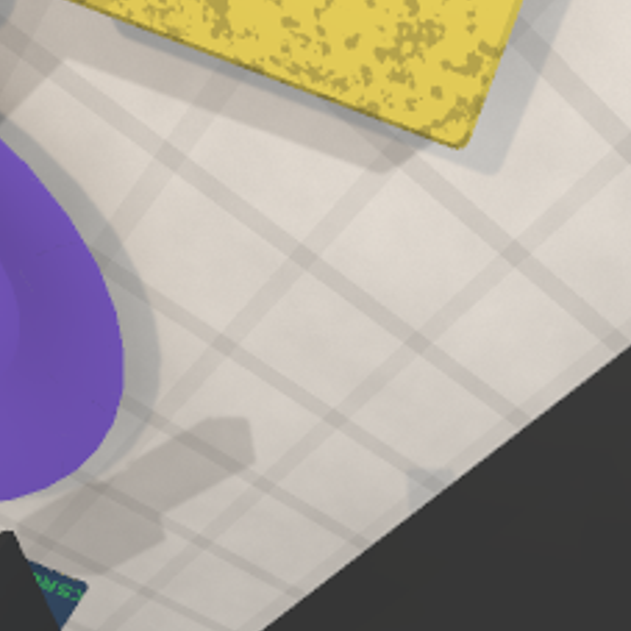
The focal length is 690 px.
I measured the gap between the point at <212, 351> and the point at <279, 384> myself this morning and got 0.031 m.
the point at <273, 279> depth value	0.286 m.
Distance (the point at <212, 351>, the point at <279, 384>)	0.031 m.
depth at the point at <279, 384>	0.315 m.
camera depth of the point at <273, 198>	0.266 m.
